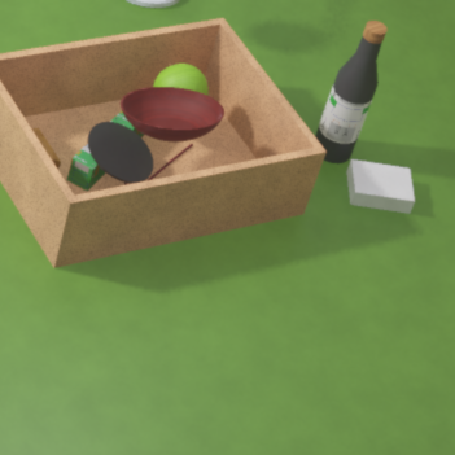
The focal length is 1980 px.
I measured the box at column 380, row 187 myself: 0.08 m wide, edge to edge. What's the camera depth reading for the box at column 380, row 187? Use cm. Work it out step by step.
Actual size = 8.0 cm, as given
Edge pixels: (347, 181), (413, 191)
Size in pixels = √((413 − 347)² + (191 − 181)²) = 67 px
Depth = focal length × actual size ÷ size in pixels = 1980 × 8.0 ÷ 67 = 236.4 cm
